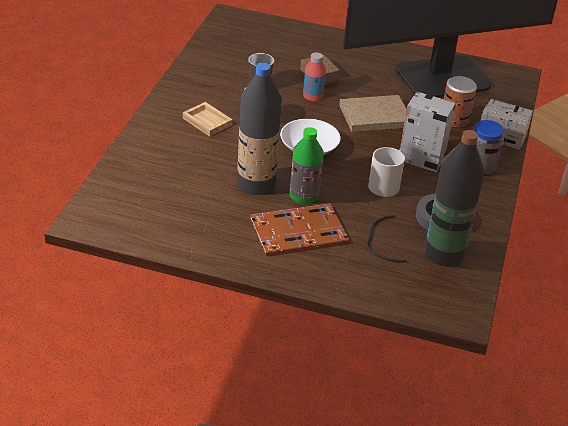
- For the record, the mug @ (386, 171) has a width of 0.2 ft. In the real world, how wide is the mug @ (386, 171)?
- 0.2 ft
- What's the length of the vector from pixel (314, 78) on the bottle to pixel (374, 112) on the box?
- 0.5 ft
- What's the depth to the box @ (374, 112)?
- 7.3 ft
